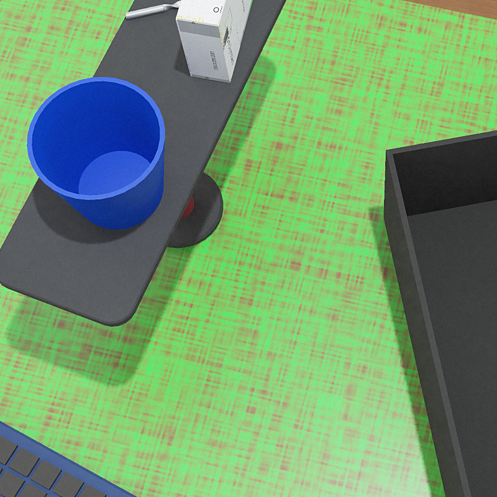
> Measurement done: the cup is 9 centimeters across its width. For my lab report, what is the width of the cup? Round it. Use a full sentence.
The span of the cup from edge to edge is 9 centimeters.
